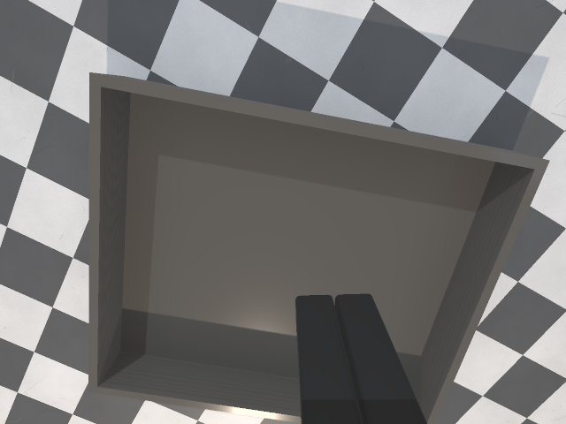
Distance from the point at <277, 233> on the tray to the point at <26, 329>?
19.1 centimeters
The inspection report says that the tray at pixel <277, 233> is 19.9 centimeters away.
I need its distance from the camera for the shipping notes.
19.9 centimeters
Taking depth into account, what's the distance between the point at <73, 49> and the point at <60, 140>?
4.7 centimeters
